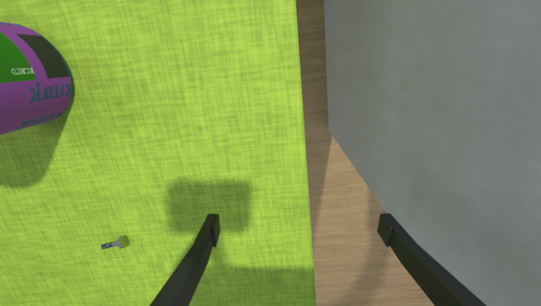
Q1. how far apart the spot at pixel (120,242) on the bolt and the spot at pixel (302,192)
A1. 17.8 centimetres

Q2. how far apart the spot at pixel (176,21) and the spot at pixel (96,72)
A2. 7.7 centimetres

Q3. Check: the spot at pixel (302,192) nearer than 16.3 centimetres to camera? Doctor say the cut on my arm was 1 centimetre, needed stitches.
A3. No

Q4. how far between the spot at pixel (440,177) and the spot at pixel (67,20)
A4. 41.3 centimetres

